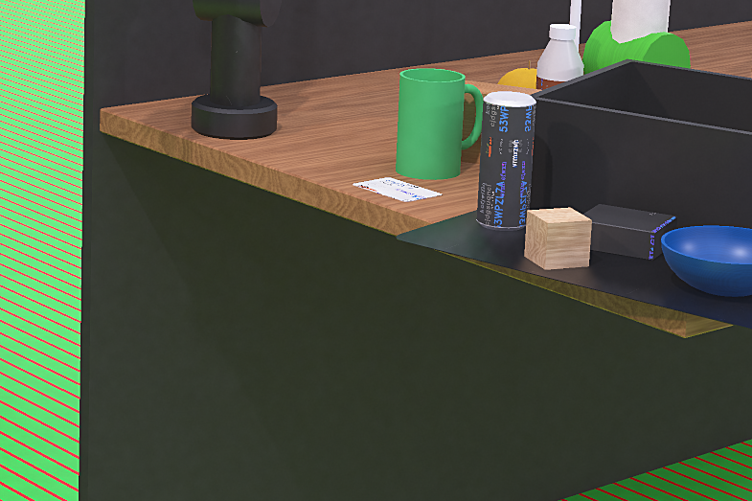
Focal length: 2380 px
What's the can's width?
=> 5 cm
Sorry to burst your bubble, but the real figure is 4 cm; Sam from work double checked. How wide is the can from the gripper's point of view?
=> 4 cm
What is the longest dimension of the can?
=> 11 cm
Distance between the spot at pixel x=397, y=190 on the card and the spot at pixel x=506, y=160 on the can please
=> 15 cm
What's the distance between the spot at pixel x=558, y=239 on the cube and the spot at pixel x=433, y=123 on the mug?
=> 26 cm
